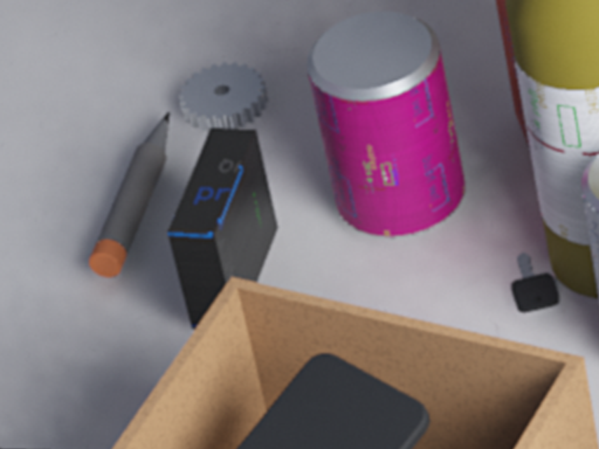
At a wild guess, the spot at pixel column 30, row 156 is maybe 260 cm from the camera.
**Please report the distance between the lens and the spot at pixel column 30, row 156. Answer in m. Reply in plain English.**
About 2.48 m from the camera.

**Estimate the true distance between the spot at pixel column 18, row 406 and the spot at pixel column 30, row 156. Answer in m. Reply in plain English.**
0.21 m

